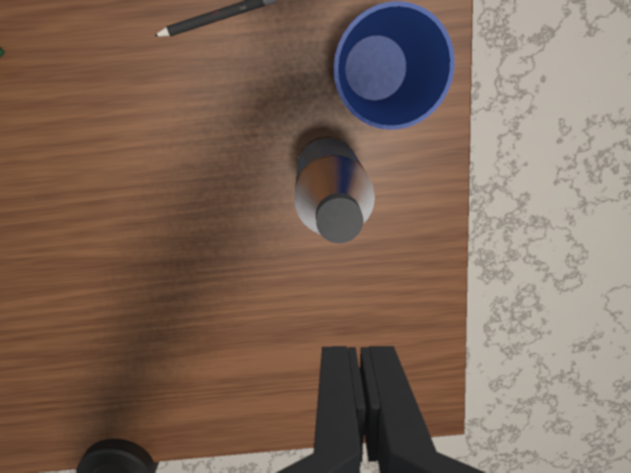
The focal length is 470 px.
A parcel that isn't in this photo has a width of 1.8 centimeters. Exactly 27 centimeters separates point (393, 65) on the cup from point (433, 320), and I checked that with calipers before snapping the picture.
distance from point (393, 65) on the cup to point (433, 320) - 27 centimeters
